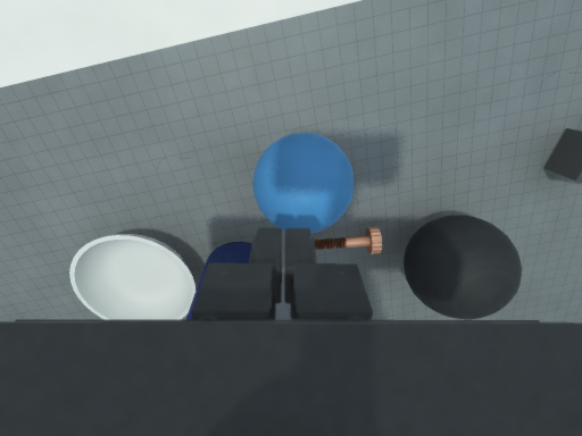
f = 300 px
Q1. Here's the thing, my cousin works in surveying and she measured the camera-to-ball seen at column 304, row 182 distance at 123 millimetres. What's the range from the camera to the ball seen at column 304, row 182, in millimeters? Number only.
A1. 123

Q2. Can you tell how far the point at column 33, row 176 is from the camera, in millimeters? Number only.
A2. 165

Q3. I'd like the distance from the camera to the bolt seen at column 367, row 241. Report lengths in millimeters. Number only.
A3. 180

